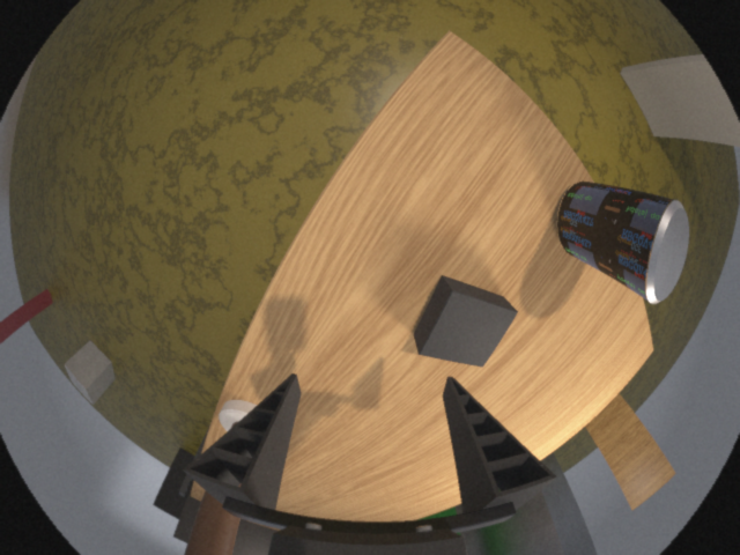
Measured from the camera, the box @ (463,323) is 18 cm away.
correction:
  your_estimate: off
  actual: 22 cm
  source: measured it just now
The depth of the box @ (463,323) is 22 cm.
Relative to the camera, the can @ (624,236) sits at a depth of 12.1 cm.
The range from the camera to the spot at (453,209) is 21.6 cm.
